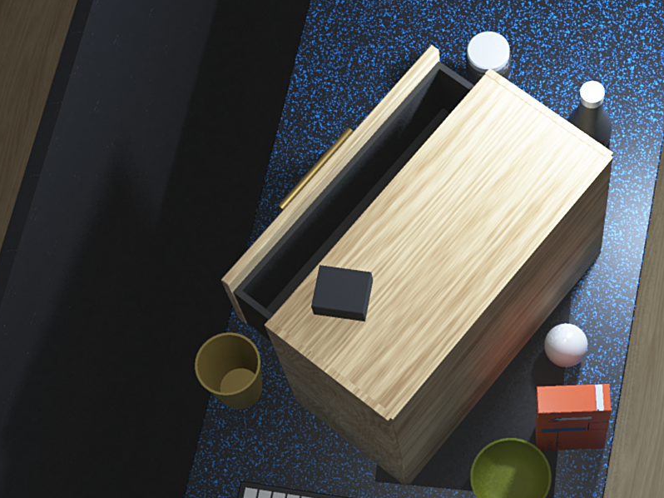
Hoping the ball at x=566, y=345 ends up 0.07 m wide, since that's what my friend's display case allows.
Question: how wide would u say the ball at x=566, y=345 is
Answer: 0.06 m

